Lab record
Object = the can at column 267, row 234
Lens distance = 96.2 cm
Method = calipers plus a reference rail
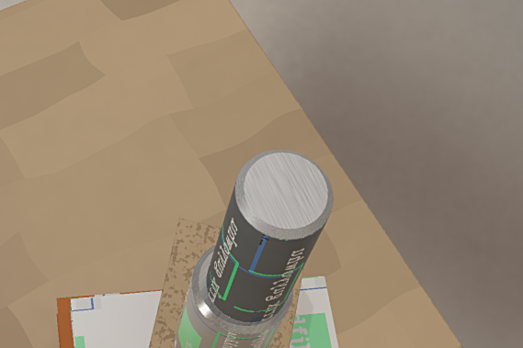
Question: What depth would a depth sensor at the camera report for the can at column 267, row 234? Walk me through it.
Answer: Depth = 96.2 cm (from the question)
Answer: 96.2 cm
